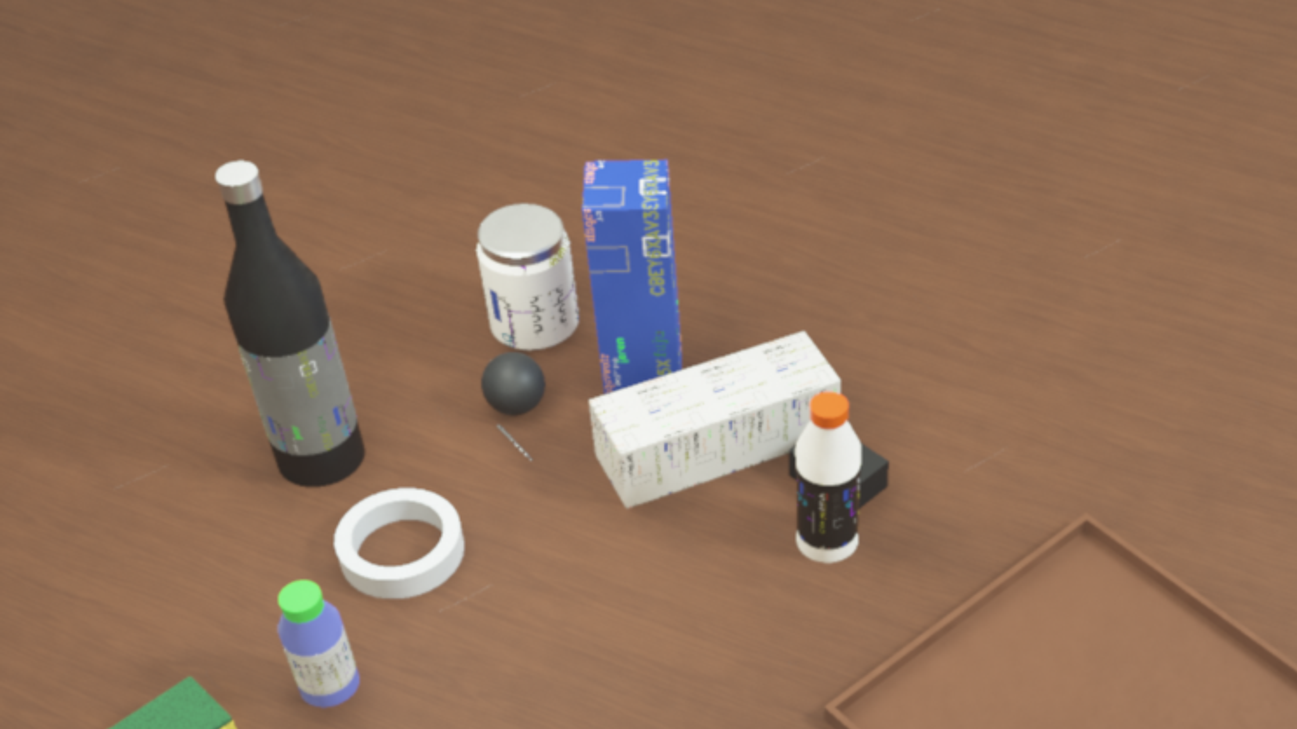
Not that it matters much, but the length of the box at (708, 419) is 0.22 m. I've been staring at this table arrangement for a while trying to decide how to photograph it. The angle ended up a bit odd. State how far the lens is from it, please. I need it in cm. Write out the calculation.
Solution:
Actual span ~ 22.0 cm (your figure)
Opposite edges: (599, 457), (837, 378)
Span in pixels = sqrt((837 - 599)**2 + (457 - 378)**2) = 251 px
Focal length ~ 1700 px
Distance from the camera = focal length * actual span / span in pixels = 1700 * 22.0 / 251 = 149.0 cm
